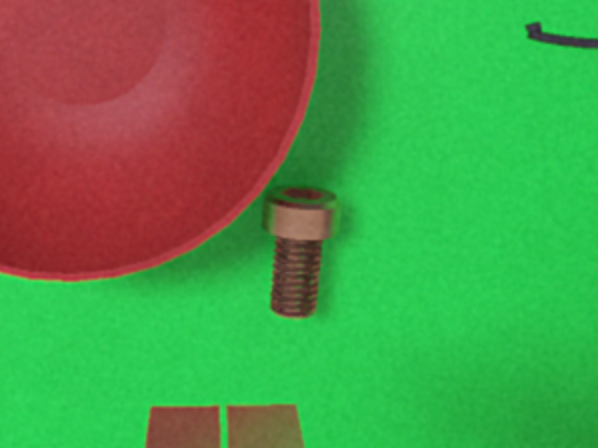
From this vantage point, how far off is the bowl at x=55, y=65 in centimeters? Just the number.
35.2
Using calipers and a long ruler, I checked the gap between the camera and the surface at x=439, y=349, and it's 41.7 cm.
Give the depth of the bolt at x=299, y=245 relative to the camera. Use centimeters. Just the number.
37.1
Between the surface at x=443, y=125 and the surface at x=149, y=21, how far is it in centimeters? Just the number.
12.6
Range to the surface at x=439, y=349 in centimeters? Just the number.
41.7
